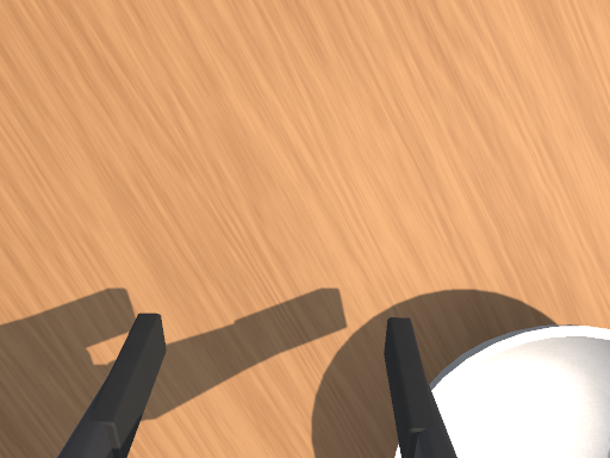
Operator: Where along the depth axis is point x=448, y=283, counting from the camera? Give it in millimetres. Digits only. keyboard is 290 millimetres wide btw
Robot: 168
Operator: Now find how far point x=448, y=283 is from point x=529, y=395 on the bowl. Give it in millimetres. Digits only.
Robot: 48
